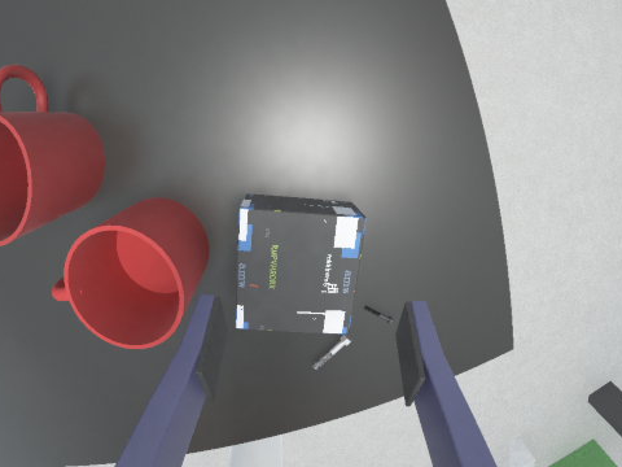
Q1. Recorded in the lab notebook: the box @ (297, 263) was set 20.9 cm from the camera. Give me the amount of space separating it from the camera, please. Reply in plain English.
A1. The box @ (297, 263) sits 20.9 cm from the camera.

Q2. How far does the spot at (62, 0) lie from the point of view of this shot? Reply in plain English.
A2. Seen from the camera, the spot at (62, 0) lies at a depth of 18.9 cm.

